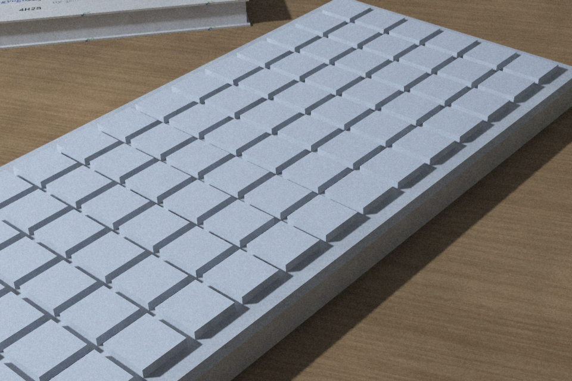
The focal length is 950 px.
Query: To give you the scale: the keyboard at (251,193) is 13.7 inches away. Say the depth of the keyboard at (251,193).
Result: 13.7 inches
